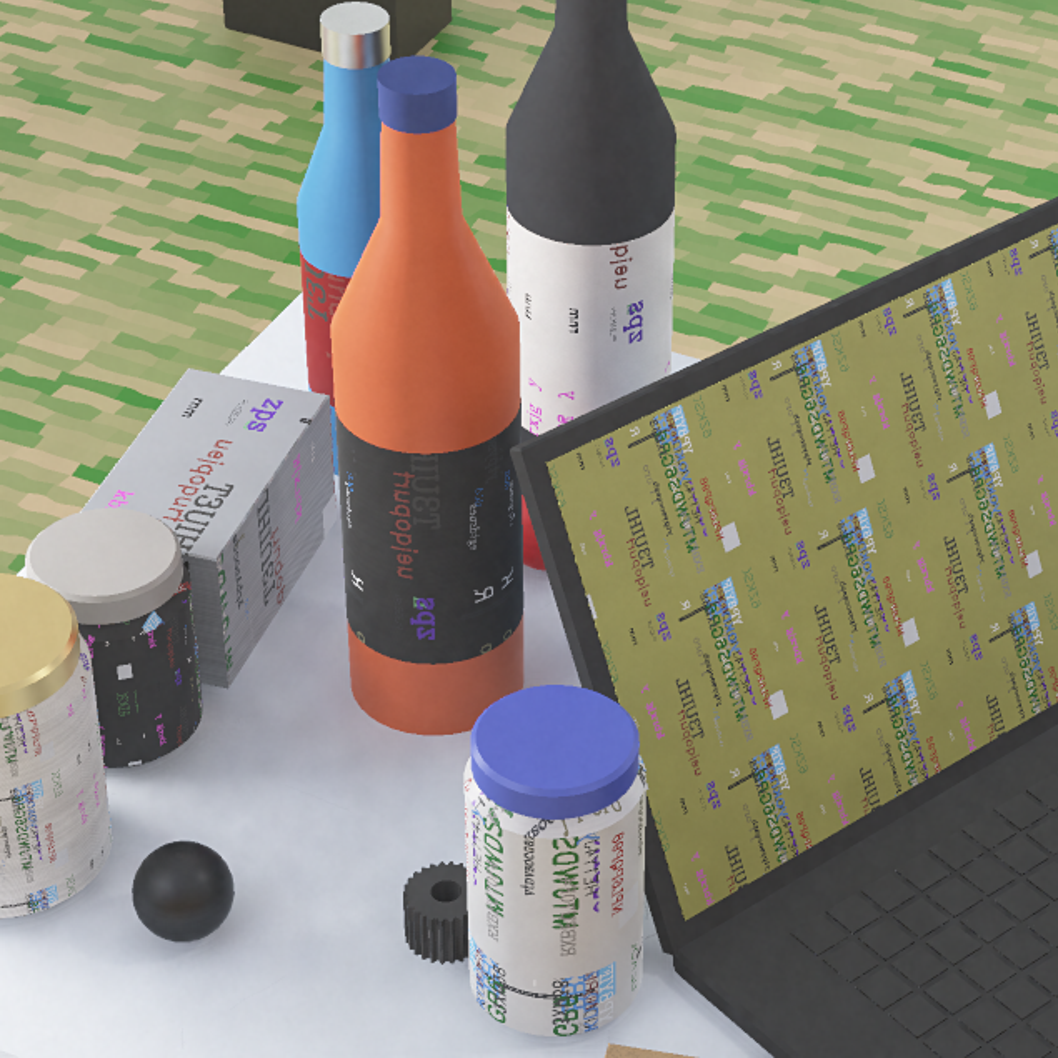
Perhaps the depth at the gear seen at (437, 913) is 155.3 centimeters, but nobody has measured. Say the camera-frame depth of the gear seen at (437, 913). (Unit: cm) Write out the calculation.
Physical span ≈ 3.8 cm
Edge pixels: (434, 865), (437, 960)
Span in the image = √((437 - 434)² + (960 - 865)²) = 95 px
Focal length ≈ 3120 px
Depth = focal length · physical span / span in the image = 3120 · 3.8 / 95 = 124.8 cm
